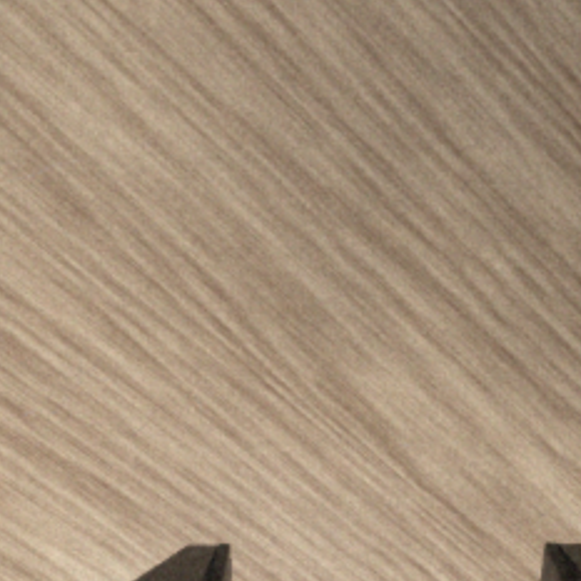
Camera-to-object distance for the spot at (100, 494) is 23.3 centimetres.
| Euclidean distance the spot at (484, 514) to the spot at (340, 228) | 8.8 centimetres |
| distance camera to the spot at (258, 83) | 20.3 centimetres |
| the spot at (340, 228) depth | 21 centimetres |
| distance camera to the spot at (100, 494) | 23.3 centimetres |
